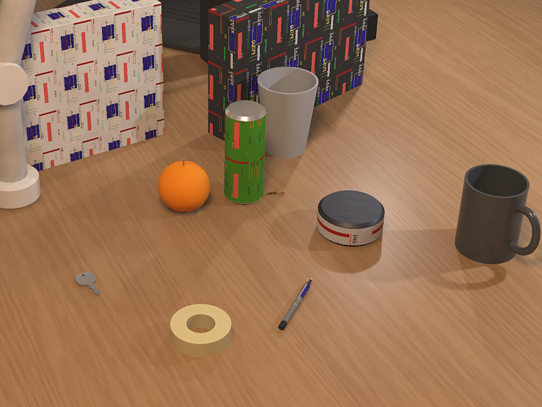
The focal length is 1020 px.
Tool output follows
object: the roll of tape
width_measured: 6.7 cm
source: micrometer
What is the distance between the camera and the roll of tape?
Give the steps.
Actual span = 6.7 cm (from the question)
Edges: (170, 330), (231, 330)
Span in pixels = 231 − 170 = 61 px
Depth = focal length × actual span / span in pixels = 1020 × 6.7 / 61 = 112.0 cm
